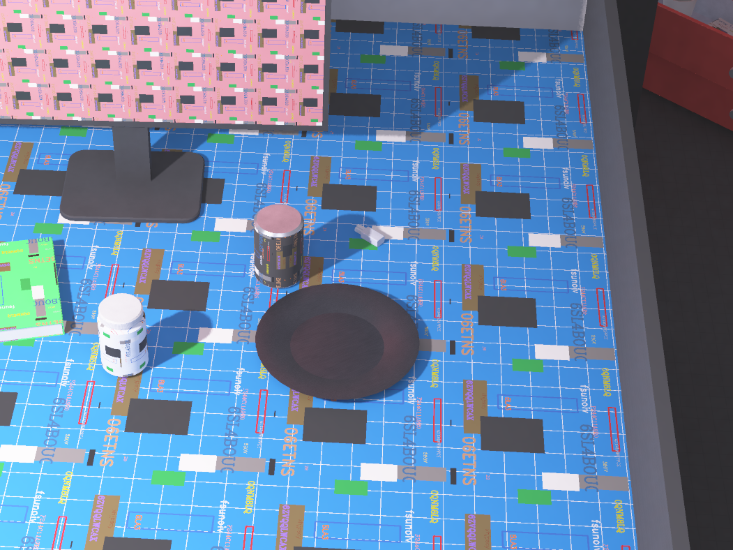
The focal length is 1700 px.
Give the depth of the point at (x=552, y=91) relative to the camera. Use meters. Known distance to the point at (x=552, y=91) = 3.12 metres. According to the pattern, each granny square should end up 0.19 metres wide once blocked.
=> 3.12
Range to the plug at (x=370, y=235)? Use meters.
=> 2.79
